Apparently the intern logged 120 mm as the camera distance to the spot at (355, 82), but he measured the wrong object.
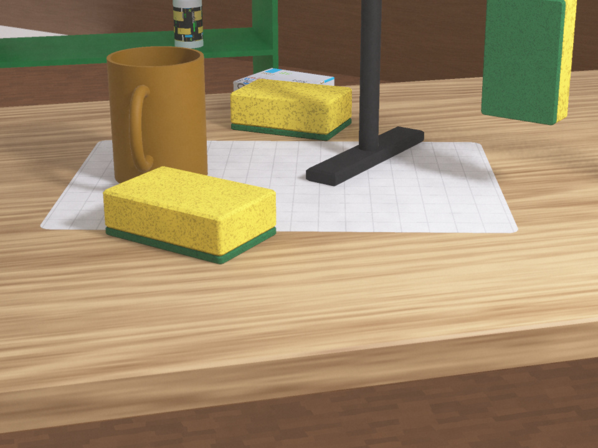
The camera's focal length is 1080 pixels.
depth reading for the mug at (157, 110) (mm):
891
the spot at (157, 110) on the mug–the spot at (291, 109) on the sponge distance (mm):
195
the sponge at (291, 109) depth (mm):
1051
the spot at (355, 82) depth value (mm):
4563
